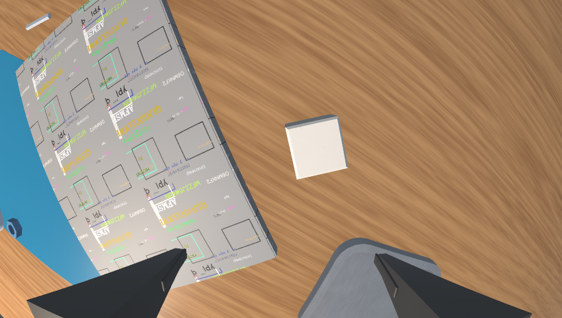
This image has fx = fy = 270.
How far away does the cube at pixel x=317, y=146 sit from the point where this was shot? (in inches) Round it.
6
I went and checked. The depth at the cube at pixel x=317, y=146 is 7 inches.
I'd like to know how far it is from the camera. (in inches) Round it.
7
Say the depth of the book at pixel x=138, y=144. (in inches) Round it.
8
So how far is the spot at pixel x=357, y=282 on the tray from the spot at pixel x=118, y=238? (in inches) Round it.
9
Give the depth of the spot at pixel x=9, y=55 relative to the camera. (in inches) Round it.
8
